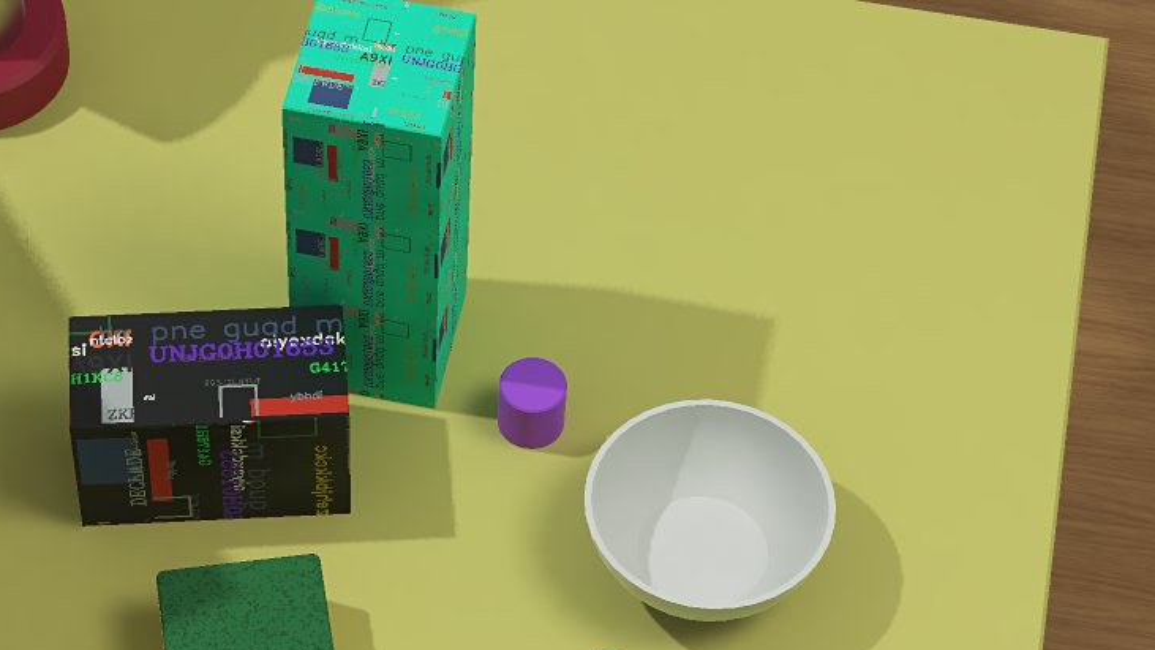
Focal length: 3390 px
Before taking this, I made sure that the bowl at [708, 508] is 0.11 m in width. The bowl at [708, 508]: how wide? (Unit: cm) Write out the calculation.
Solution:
Actual size ≈ 11.0 cm (from the question)
Answer: 11.0 cm
